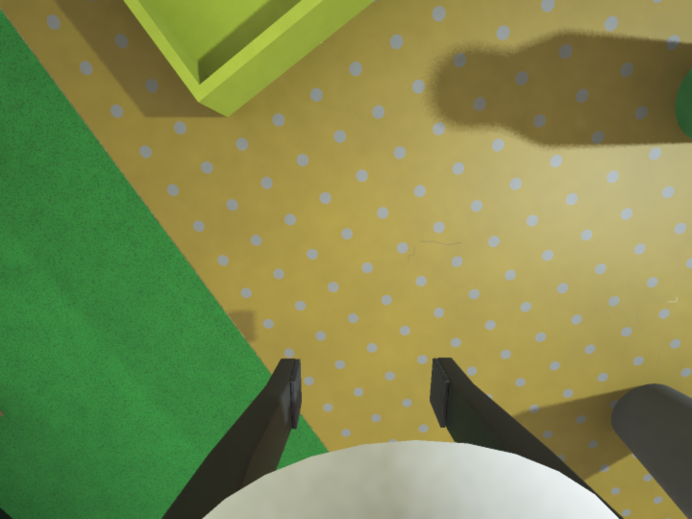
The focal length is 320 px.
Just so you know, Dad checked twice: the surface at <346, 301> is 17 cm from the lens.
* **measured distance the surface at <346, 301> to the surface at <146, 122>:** 12.9 cm
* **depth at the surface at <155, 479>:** 88 cm
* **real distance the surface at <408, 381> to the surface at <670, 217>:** 15.7 cm
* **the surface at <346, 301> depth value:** 17 cm
